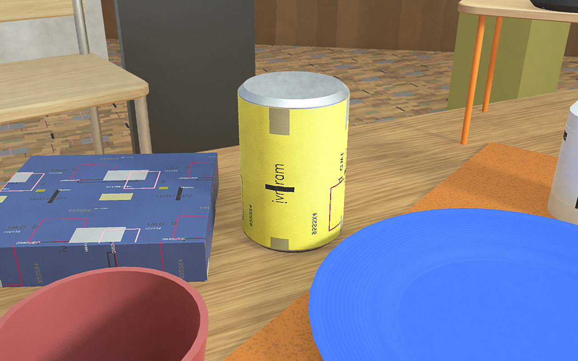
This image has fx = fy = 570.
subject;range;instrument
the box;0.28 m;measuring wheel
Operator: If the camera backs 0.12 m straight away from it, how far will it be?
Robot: 0.4 m
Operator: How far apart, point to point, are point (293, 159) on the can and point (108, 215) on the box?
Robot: 0.096 m
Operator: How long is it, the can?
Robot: 0.093 m
